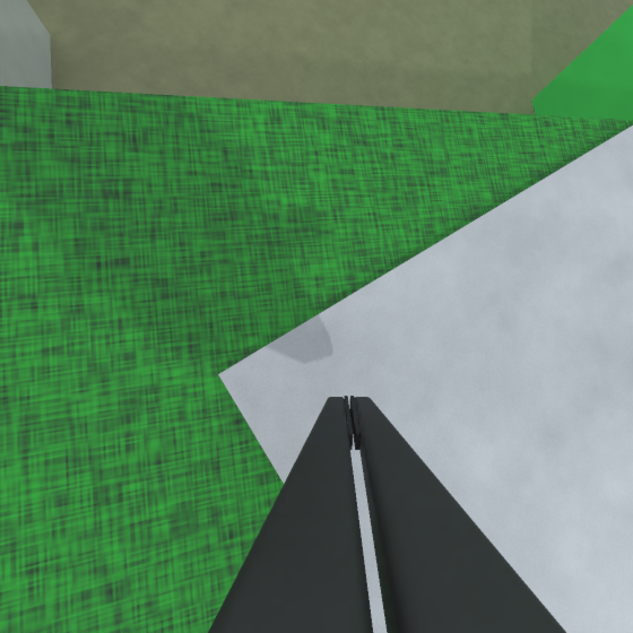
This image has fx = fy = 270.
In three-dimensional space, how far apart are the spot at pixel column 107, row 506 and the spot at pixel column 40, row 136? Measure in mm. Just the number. 159
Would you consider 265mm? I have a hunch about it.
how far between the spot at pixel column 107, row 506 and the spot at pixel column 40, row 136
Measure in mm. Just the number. 159
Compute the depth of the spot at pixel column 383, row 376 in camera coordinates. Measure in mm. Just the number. 128
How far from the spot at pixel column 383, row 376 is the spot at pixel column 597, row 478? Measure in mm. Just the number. 134
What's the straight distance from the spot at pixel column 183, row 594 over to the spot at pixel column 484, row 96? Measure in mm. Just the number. 1714
